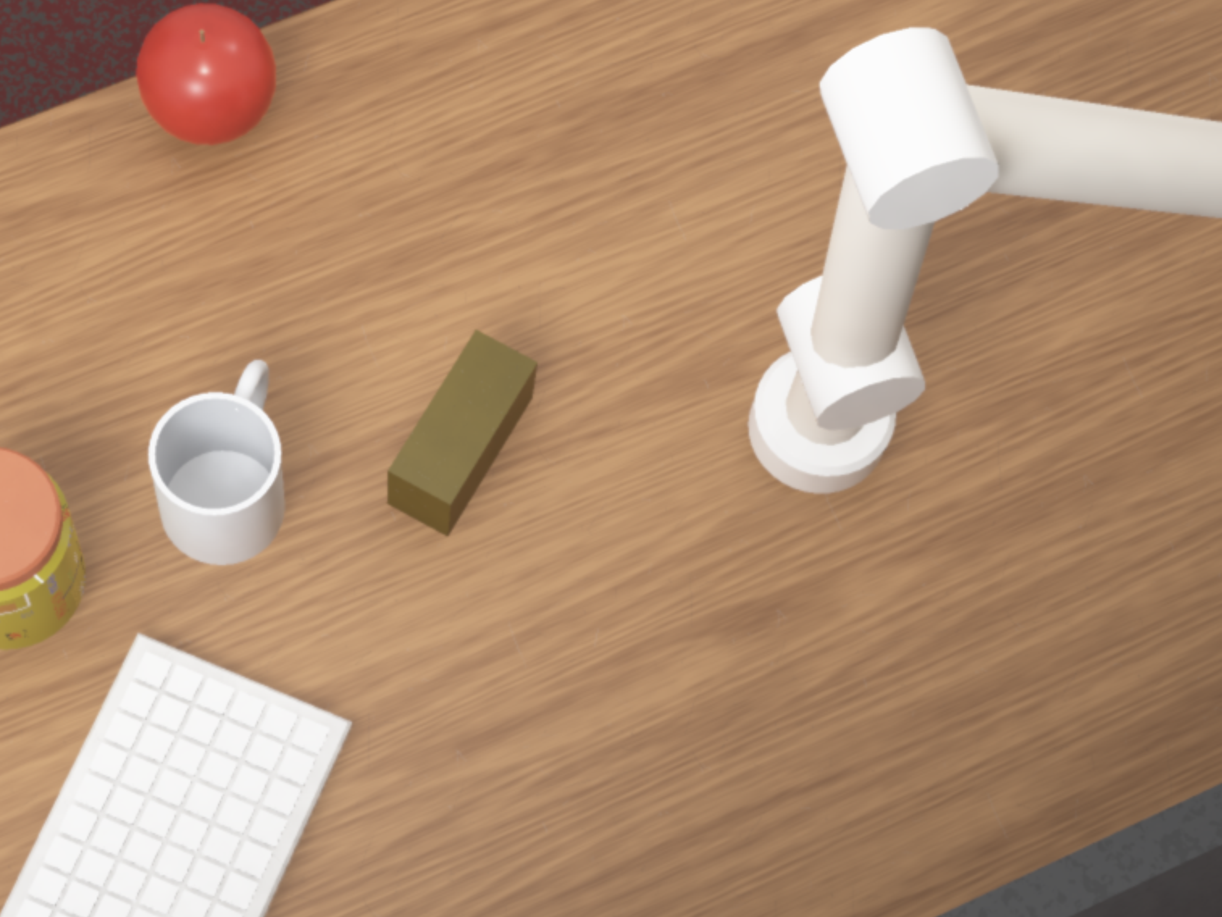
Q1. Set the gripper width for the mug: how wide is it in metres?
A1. 0.07 m

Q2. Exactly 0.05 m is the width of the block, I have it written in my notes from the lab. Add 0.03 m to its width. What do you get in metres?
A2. 0.08 m

